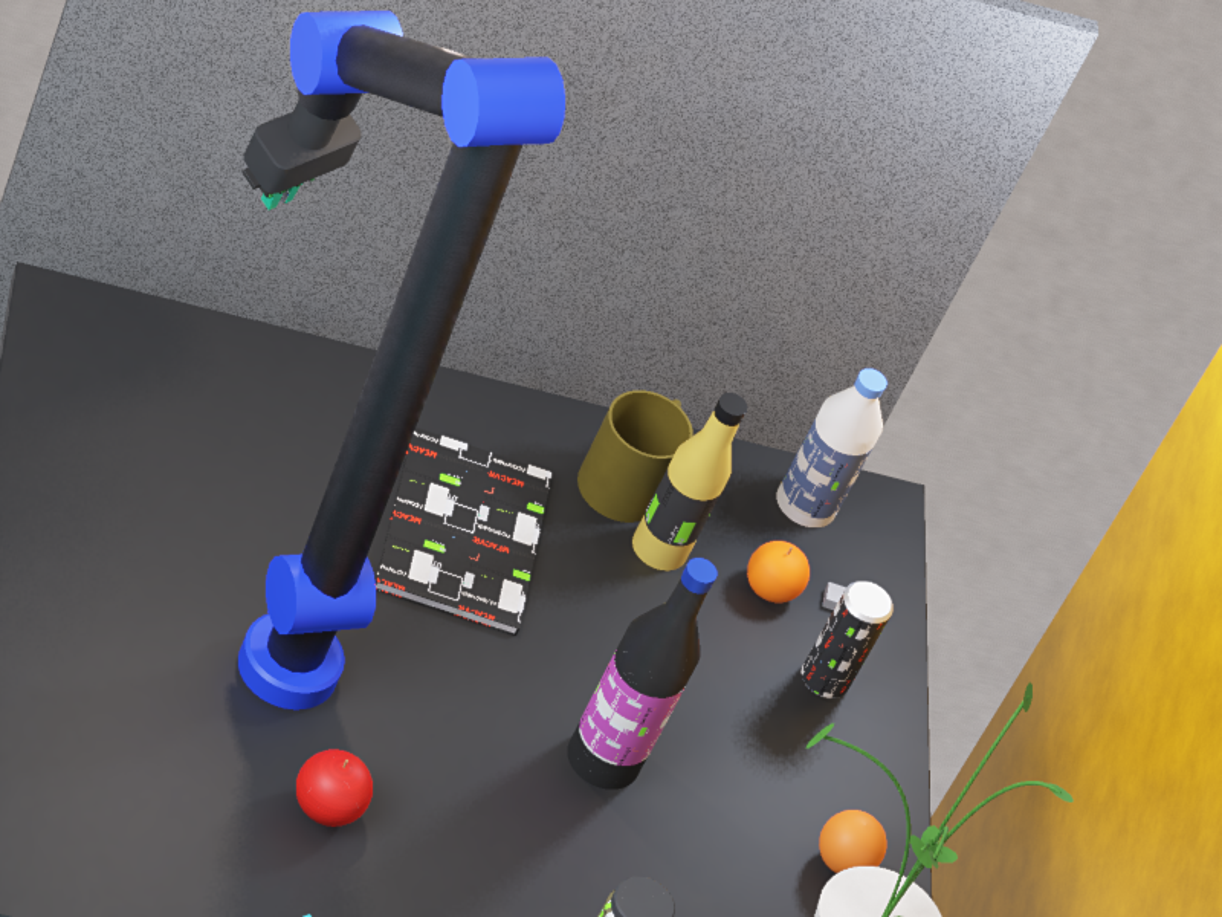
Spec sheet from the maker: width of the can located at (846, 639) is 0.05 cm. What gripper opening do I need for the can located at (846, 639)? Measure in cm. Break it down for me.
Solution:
0.05 cm can't be right, so I'll go by the picture.
Depth ≈ 479.7 cm
Edge pixels: (824, 627), (868, 651)
Apparent size = √((868 - 824)² + (651 - 627)²) = 50 px
Focal length ≈ 4750 px
True size = depth × apparent size / focal length = 479.7 × 50 / 4750 = 5.0 cm
